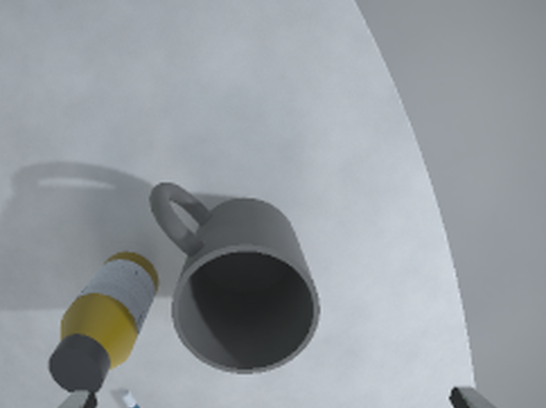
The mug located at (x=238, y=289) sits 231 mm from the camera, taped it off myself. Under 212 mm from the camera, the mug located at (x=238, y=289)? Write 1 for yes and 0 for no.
0

